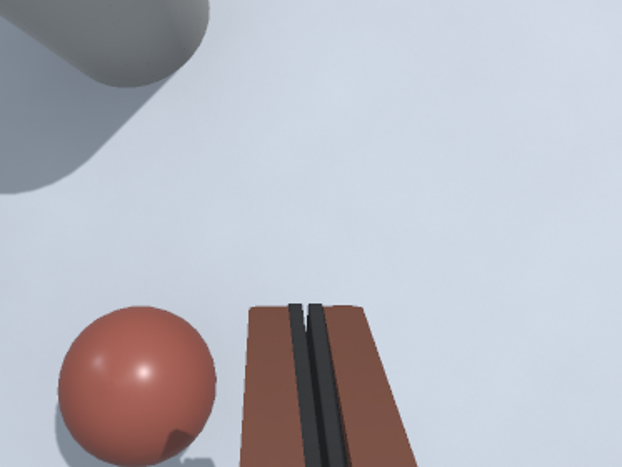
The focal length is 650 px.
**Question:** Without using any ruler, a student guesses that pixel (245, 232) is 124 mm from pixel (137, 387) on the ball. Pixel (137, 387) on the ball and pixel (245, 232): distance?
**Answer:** My estimate is 66 mm.

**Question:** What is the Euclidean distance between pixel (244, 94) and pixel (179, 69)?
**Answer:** roughly 25 mm

